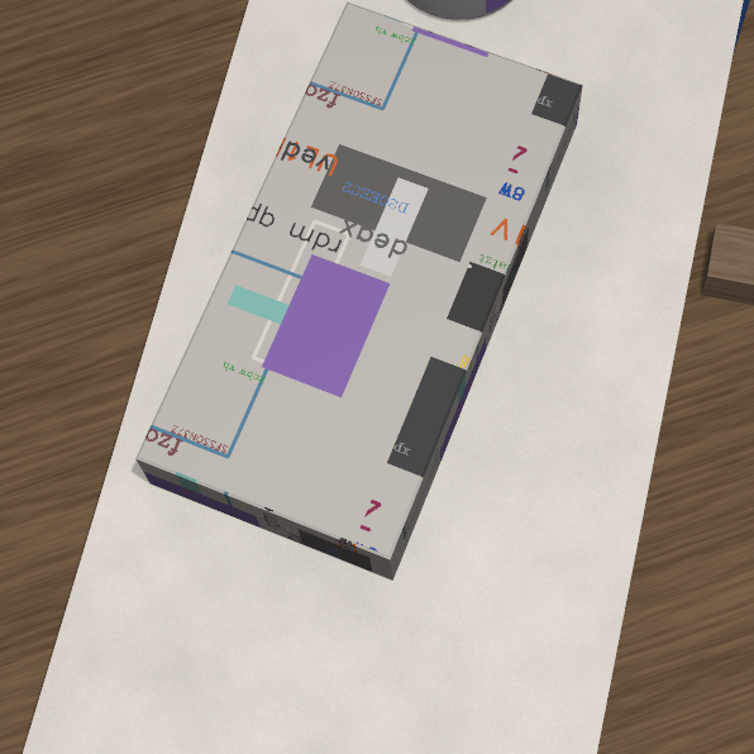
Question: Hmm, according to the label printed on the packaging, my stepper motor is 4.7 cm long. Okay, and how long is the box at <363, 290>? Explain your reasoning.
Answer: Depth: about 63.8 cm
Endpoints: (261, 527), (457, 41)
Span in pixels = sqrt((457 - 261)^2 + (527 - 41)^2) = 524 px
Focal length: about 1960 px
True span = depth * span in pixels / focal length = 63.8 * 524 / 1960 = 17.1 cm
